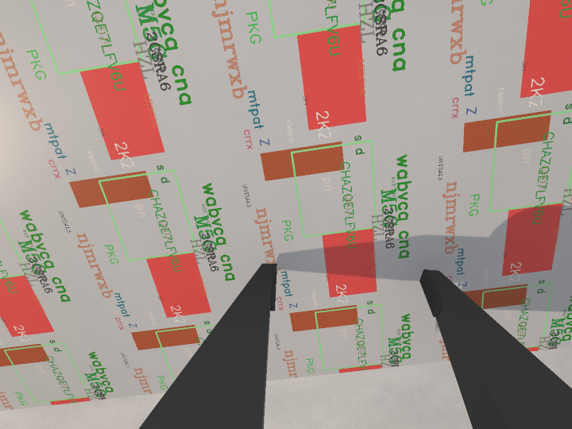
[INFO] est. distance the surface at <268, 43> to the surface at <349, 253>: 7.2 centimetres
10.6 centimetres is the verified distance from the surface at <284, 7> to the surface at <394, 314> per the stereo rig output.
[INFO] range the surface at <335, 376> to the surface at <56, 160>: 12.5 centimetres
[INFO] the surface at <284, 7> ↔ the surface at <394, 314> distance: 10.6 centimetres
